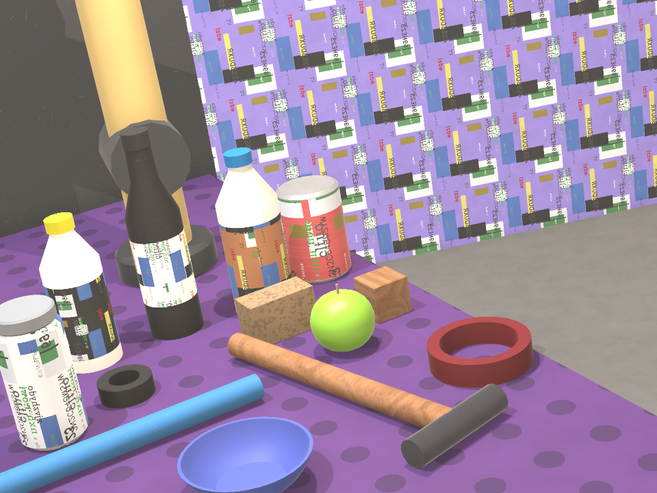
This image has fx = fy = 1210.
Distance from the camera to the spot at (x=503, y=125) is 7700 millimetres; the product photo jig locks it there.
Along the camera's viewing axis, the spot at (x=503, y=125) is 7700 millimetres out.
